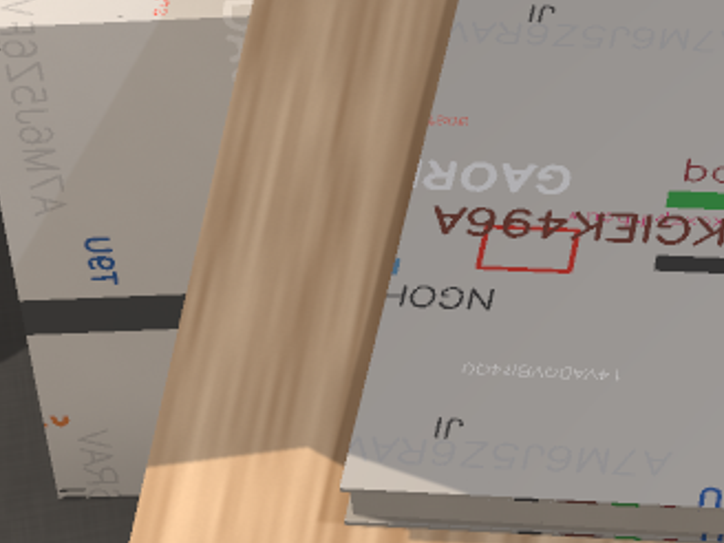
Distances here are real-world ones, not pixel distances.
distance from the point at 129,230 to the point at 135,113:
0.04 meters
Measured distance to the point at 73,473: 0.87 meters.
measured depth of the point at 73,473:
0.87 meters
